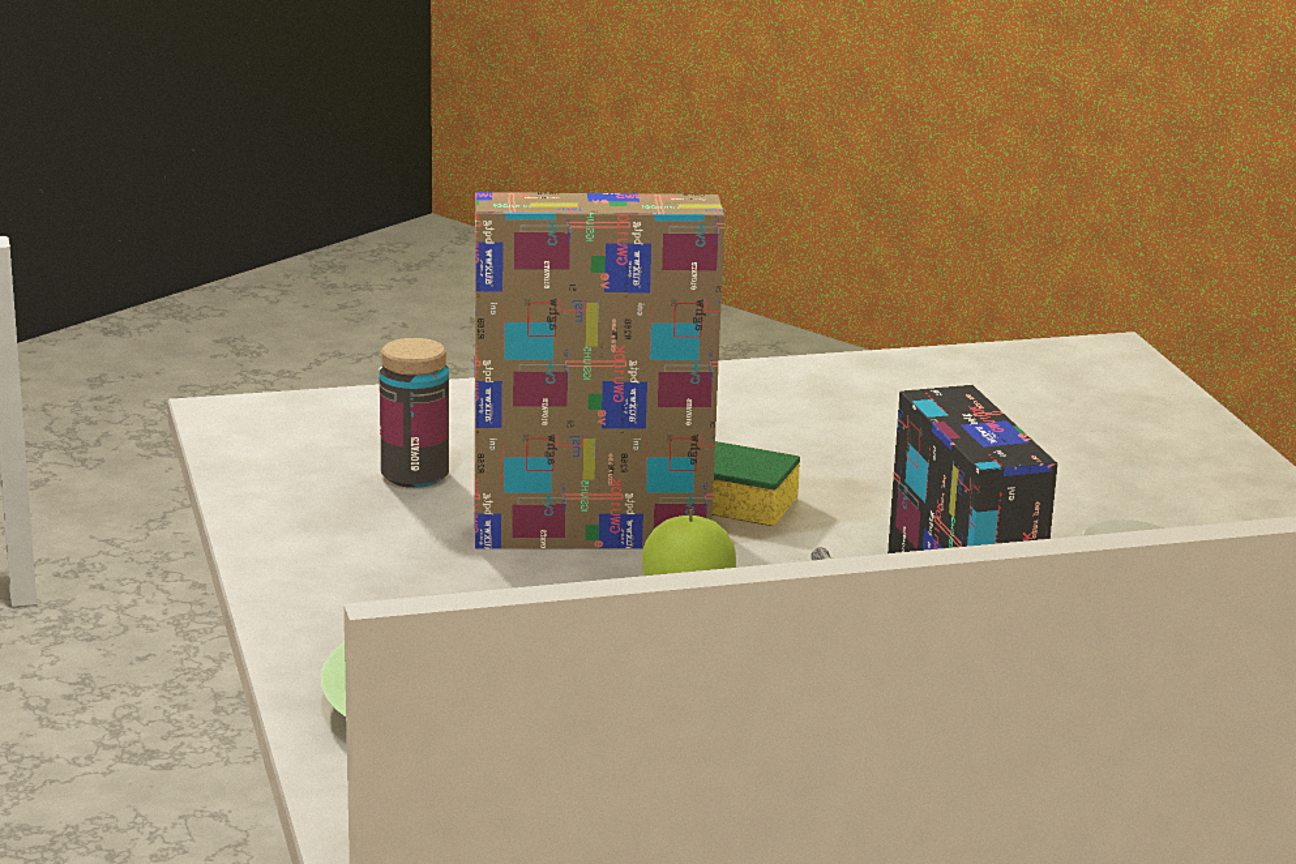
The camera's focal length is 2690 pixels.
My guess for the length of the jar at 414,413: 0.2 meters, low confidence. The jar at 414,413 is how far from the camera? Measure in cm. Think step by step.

Actual span ≈ 13.2 cm
Edges: (414, 338), (414, 487)
Apparent span = 487 - 338 = 149 px
Depth = focal length · actual span / apparent span = 2690 · 13.2 / 149 = 238.3 cm
